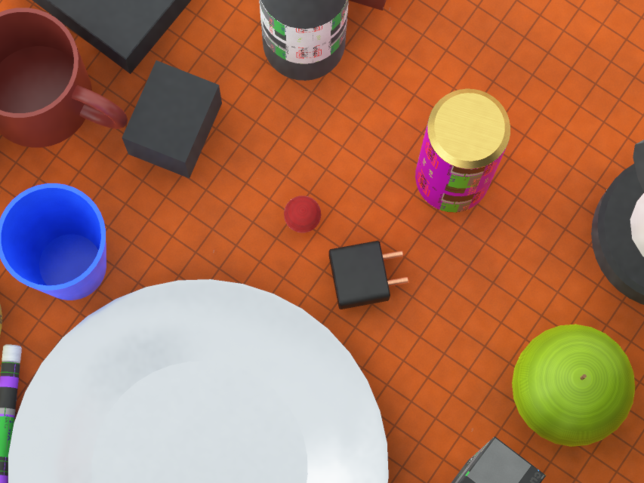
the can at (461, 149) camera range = 110.5 centimetres
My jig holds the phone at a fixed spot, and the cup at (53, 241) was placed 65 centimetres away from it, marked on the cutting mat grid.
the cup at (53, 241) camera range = 65 centimetres
